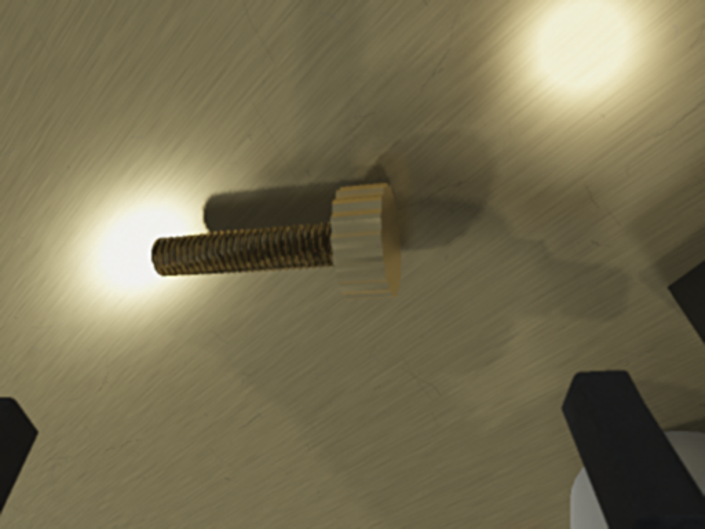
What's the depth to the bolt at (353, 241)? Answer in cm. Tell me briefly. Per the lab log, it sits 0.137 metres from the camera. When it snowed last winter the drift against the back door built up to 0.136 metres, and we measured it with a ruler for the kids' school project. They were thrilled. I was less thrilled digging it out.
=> Using the given value, 13.7 cm.
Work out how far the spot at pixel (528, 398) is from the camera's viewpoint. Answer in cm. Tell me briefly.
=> 18.6 cm from the camera.
